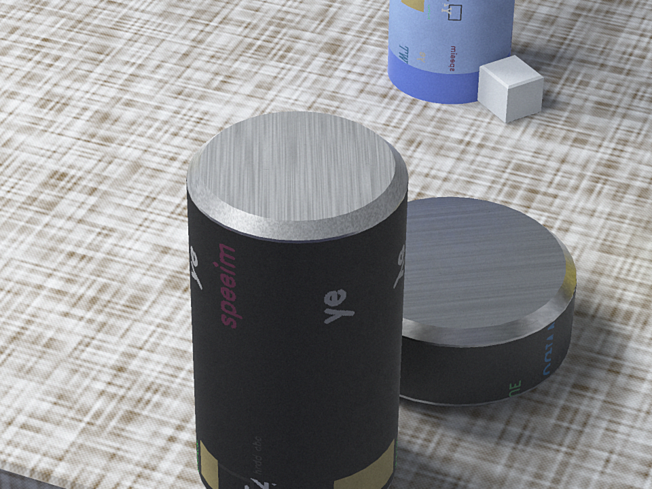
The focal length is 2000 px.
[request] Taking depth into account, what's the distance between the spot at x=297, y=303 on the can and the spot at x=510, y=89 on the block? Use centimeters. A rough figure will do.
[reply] 27 cm
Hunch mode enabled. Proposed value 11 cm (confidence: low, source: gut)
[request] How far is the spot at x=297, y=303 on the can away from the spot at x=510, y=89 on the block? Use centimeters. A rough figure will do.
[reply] 27 cm
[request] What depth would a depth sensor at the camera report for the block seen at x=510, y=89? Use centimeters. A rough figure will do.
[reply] 83 cm
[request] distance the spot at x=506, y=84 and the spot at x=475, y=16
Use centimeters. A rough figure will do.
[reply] 3 cm
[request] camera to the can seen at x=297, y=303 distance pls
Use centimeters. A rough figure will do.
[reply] 58 cm
